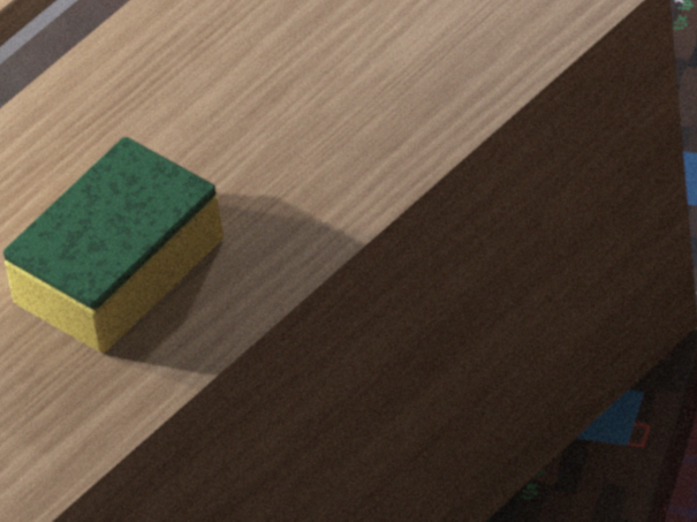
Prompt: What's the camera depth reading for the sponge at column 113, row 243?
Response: 8.9 feet.

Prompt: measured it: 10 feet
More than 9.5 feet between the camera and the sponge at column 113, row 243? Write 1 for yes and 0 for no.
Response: 1

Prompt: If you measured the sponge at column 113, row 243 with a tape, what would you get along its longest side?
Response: 0.3 feet.

